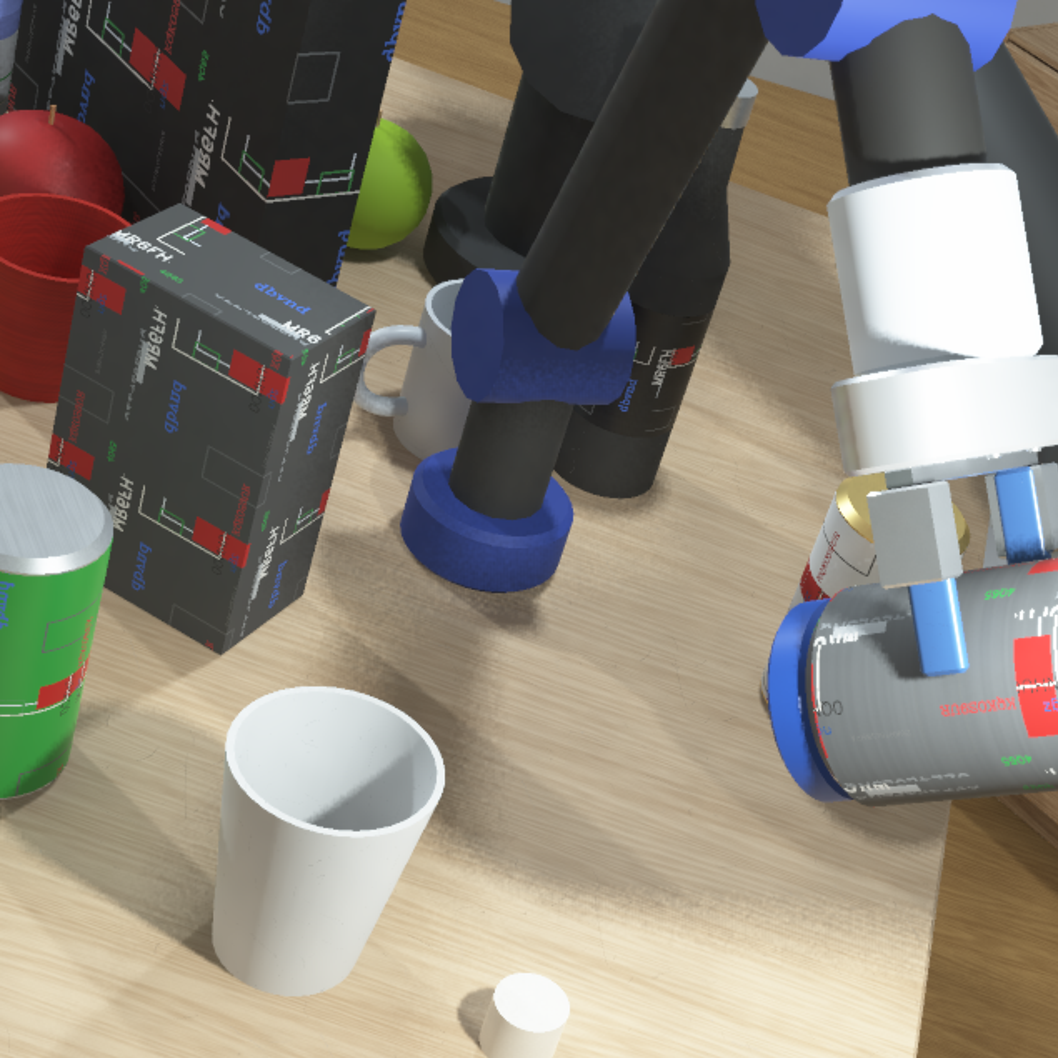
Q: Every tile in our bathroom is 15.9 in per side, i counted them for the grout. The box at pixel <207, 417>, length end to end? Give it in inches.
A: 6.8
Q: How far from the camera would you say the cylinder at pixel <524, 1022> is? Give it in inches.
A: 34.2
